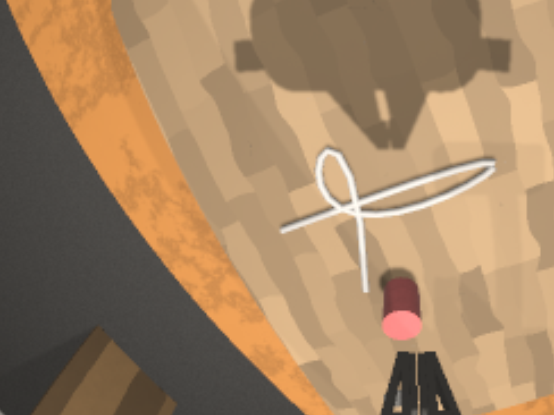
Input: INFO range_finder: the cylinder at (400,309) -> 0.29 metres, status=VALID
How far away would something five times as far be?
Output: 1.45 metres.
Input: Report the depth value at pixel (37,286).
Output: 2.189 metres.
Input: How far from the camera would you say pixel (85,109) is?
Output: 0.35 metres.
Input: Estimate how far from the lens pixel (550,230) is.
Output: 0.273 metres.
